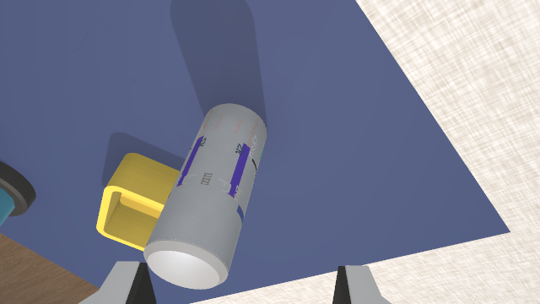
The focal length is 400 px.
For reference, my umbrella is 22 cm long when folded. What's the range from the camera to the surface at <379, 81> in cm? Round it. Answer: 28 cm.
